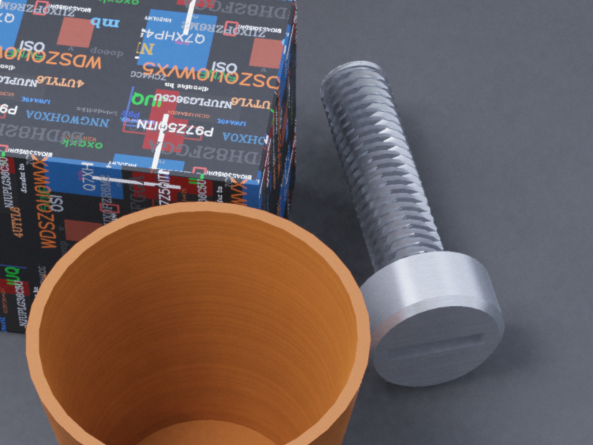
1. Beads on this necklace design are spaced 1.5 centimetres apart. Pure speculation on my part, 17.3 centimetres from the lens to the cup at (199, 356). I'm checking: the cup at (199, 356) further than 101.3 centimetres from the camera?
Nope.
